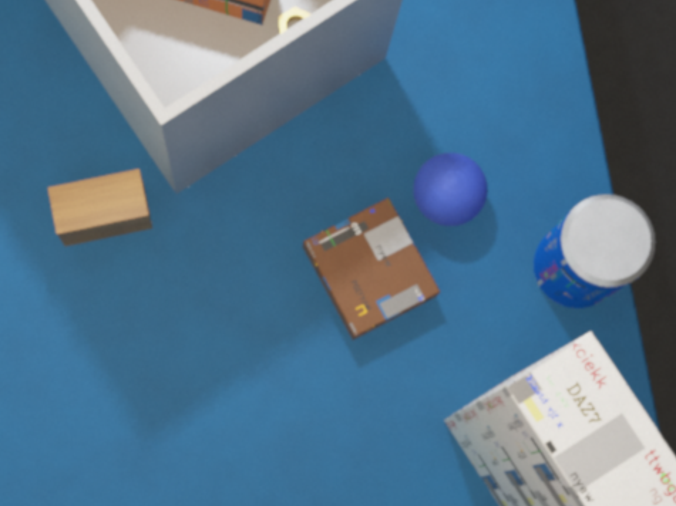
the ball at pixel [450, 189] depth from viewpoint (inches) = 47.3
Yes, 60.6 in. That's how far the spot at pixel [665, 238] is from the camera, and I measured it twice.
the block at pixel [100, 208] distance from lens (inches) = 46.6
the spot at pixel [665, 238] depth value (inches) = 60.6
